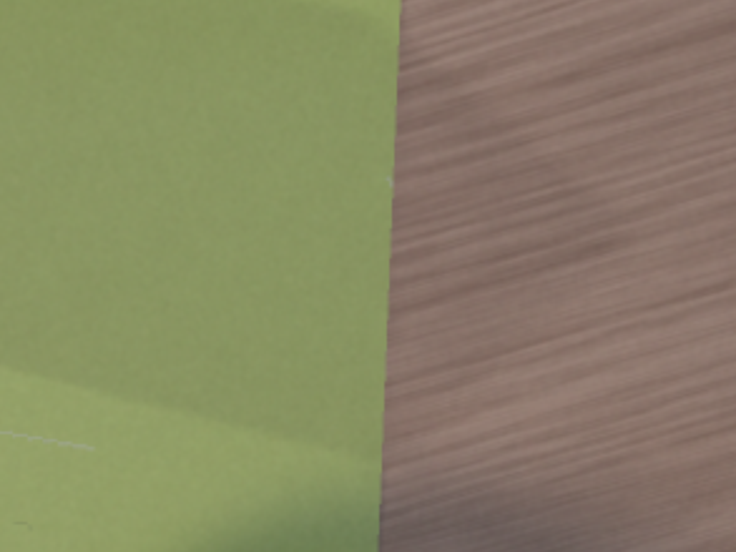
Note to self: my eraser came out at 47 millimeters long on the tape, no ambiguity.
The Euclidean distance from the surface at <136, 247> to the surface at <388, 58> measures 42 millimeters.
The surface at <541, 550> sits 266 millimeters from the camera.
